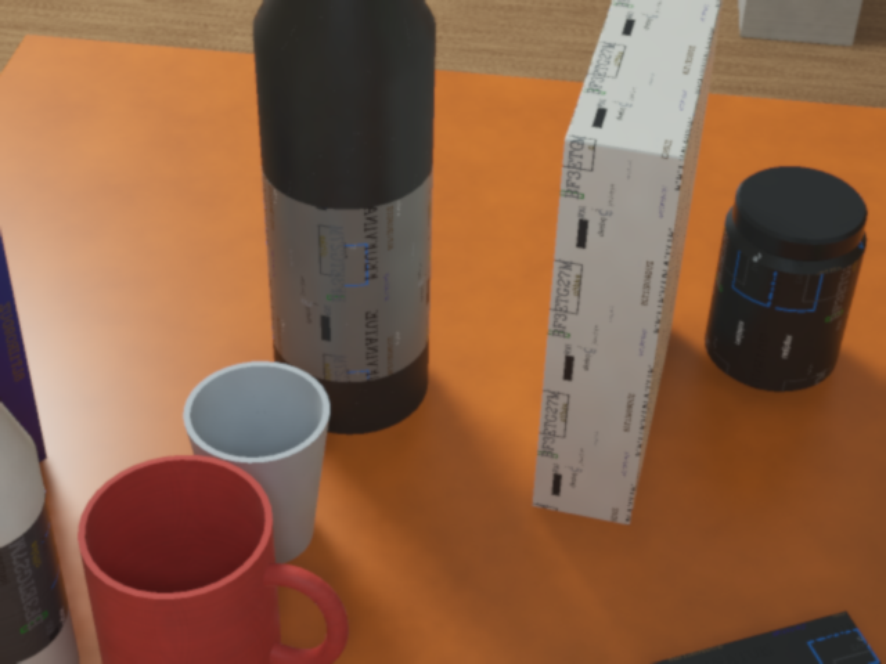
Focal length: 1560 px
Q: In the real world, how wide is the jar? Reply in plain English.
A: The jar measures 7.6 centimeters across.
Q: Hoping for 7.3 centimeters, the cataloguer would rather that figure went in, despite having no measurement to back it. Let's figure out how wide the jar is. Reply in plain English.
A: In reality, the jar is 7.6 centimeters wide.
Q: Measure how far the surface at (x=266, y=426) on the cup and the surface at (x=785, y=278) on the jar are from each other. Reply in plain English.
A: As the crow flies, the surface at (x=266, y=426) on the cup to the surface at (x=785, y=278) on the jar is 28.8 centimeters.
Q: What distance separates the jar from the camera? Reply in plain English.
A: The distance between the lens and the jar is 83.7 centimeters.
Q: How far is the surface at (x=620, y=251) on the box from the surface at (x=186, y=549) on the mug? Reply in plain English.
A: Going straight from the surface at (x=620, y=251) on the box to the surface at (x=186, y=549) on the mug covers 25.3 centimeters.
